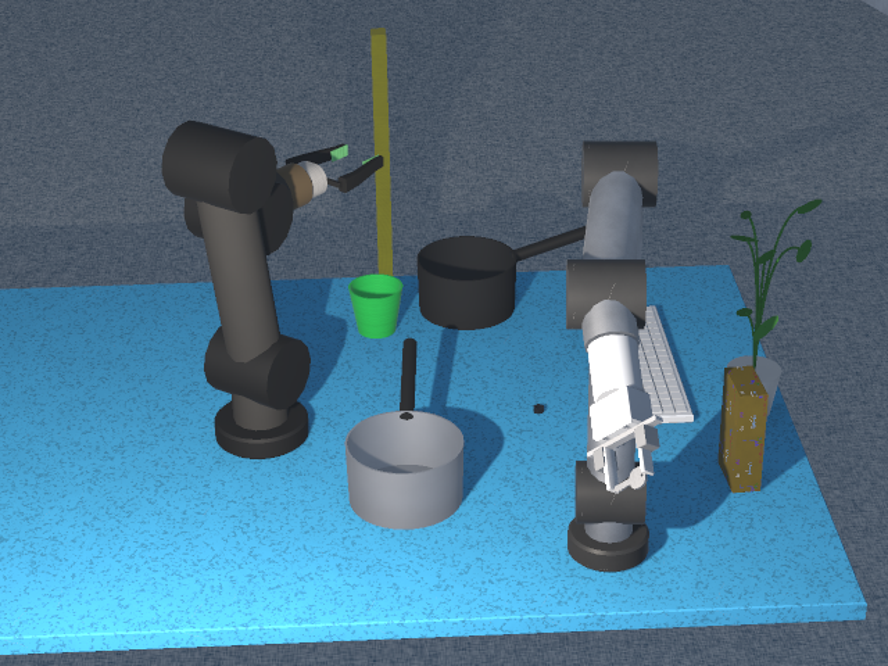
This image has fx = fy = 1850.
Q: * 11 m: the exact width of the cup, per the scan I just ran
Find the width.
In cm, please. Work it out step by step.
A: 11 m can't be right, so I'll go by the picture.
Depth ≈ 306.7 cm
Opposite edges: (353, 305), (398, 305)
Apparent span = 398 - 353 = 45 px
Actual span = depth · apparent span / focal length = 306.7 · 45 / 1850 = 7.5 cm
